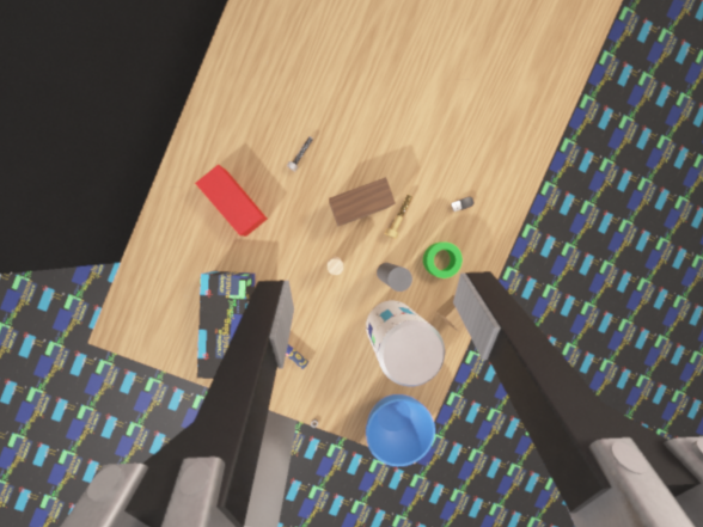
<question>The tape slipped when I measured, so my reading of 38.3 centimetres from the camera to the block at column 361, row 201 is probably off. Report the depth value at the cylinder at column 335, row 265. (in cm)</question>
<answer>about 34.2 centimetres</answer>
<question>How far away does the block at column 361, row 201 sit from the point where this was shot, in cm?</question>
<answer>about 34.2 centimetres</answer>
